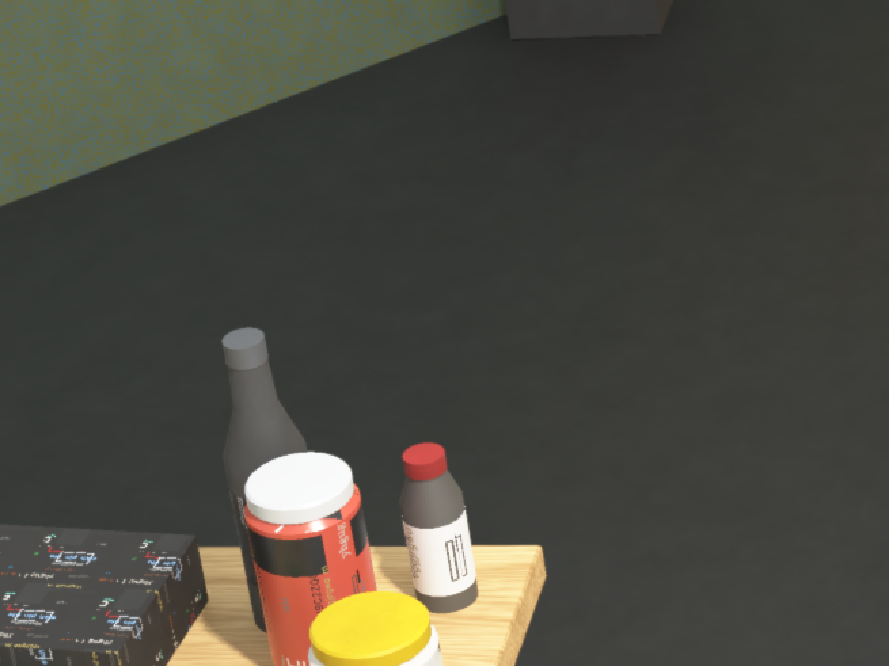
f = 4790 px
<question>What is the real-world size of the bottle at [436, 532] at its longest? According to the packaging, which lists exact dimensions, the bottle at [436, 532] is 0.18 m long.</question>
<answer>0.18 m</answer>
